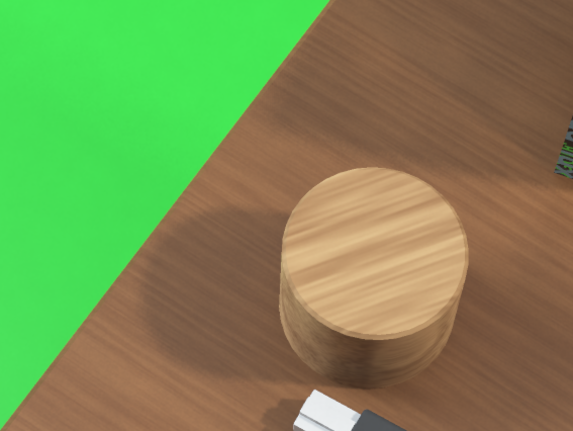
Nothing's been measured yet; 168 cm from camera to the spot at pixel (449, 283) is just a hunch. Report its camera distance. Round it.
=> It's 55 cm away.
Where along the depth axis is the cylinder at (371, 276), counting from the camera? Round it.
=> Roughly 55 cm from the viewpoint.
